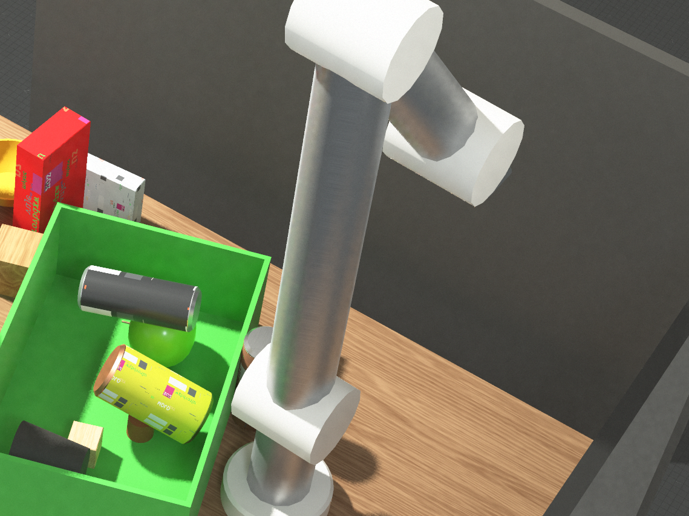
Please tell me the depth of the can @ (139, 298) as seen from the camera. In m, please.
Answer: Approx. 2.33 metres
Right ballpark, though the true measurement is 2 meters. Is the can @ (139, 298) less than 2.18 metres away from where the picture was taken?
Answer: Yes
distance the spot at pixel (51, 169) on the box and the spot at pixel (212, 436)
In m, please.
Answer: Approx. 0.35 metres
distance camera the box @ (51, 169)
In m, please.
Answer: Approx. 2.08 metres
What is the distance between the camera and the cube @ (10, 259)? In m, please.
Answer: Approx. 2.09 metres
